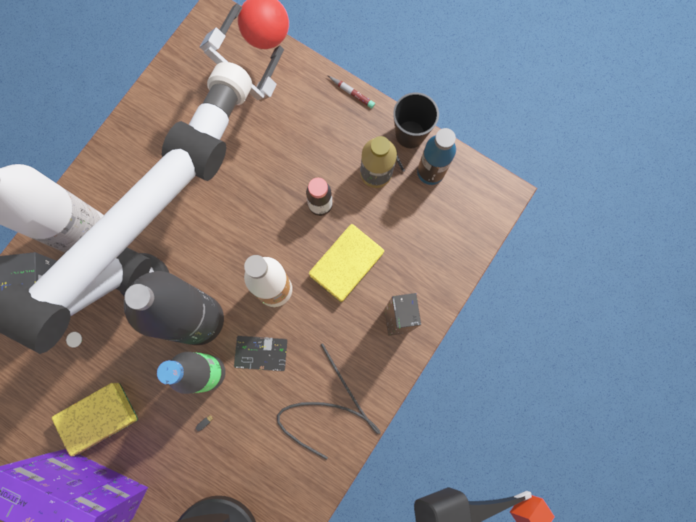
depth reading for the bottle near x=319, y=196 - 0.98 m
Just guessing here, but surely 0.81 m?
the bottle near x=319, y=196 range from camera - 0.98 m
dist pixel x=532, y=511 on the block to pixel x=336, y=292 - 0.437 m
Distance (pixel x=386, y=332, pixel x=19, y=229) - 0.578 m
